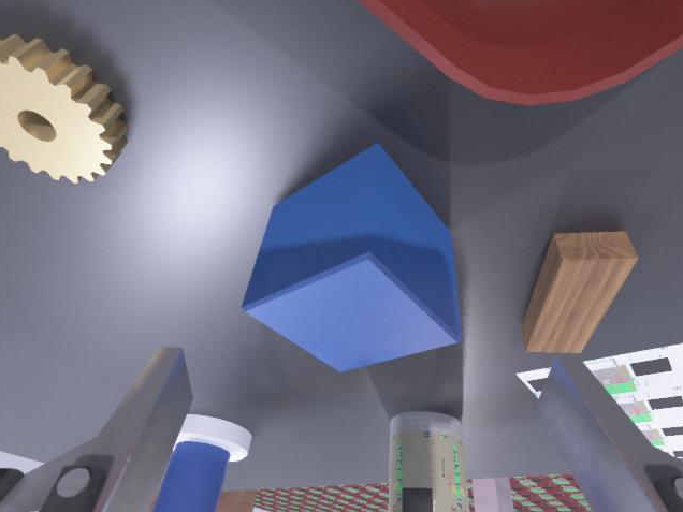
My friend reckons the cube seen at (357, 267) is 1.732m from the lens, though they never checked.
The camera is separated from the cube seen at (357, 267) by 0.109m.
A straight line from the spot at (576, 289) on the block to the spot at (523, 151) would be 0.066m long.
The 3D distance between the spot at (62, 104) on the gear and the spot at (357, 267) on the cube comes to 0.107m.
